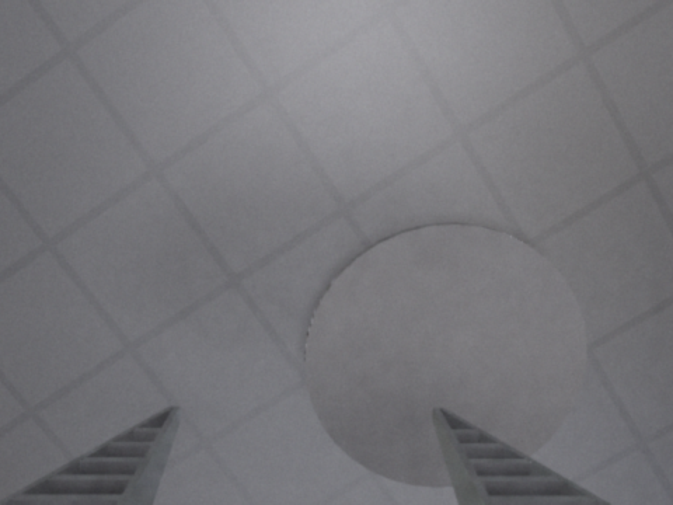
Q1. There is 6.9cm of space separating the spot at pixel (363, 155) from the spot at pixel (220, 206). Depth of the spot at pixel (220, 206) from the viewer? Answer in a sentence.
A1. Along the camera's viewing axis, the spot at pixel (220, 206) is 26.2cm out.

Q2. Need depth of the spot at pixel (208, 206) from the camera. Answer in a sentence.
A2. The camera is separated from the spot at pixel (208, 206) by 26.1cm.

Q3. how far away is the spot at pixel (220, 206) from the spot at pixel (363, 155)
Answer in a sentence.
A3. A straight line from the spot at pixel (363, 155) to the spot at pixel (220, 206) would be 6.9cm long.

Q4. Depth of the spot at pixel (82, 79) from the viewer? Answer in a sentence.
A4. The depth at the spot at pixel (82, 79) is 24.6cm.

